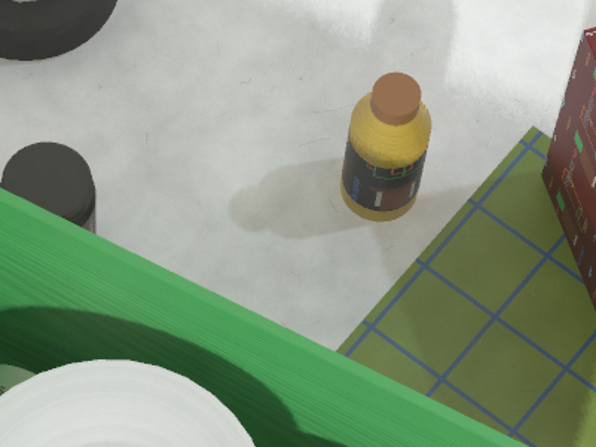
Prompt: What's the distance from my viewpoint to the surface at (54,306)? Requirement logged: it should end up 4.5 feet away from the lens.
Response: 6.3 feet

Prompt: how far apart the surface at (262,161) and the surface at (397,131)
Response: 0.4 feet

